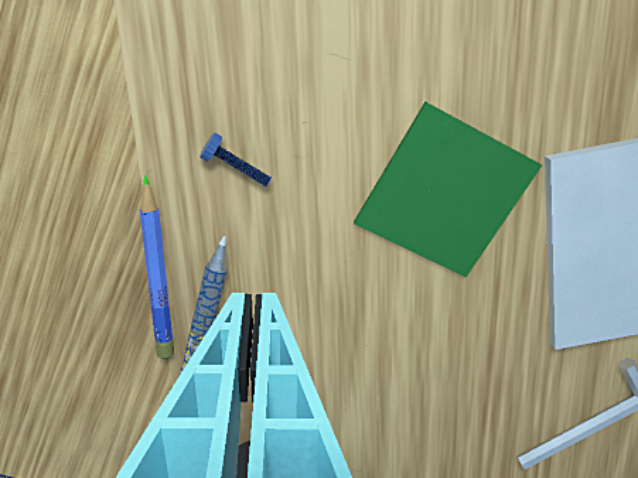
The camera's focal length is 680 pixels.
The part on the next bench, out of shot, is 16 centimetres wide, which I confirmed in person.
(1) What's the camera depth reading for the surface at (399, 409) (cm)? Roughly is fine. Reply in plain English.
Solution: It's 34 centimetres away.
